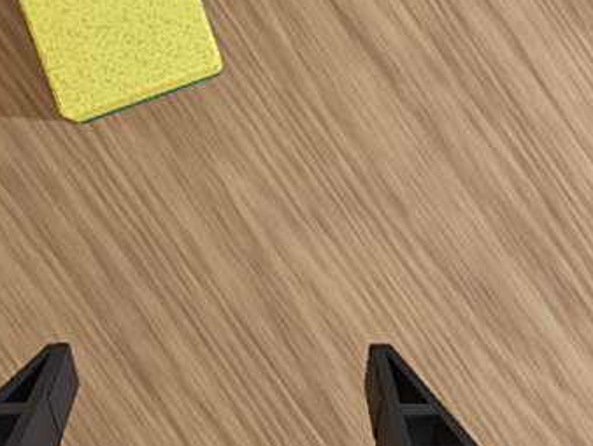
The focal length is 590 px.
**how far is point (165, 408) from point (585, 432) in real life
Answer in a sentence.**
The straight-line distance between point (585, 432) and point (165, 408) is 19.7 cm.

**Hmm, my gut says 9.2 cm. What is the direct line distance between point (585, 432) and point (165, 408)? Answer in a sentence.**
The Euclidean distance from point (585, 432) to point (165, 408) measures 19.7 cm.

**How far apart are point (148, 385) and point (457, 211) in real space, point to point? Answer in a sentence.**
Measured in 3D, the distance from point (148, 385) to point (457, 211) is 16.5 cm.

